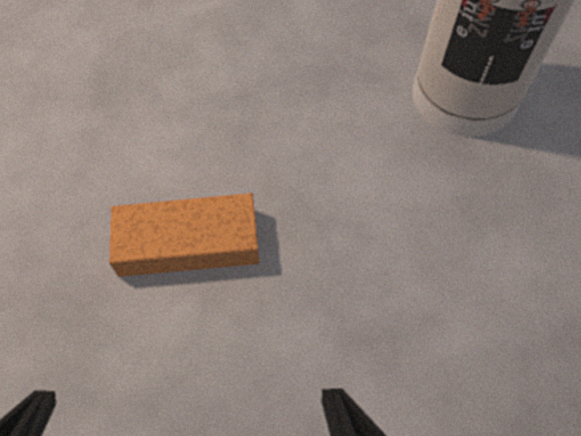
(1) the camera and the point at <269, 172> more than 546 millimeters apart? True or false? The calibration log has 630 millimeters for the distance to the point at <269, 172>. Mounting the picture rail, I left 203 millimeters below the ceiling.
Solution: True
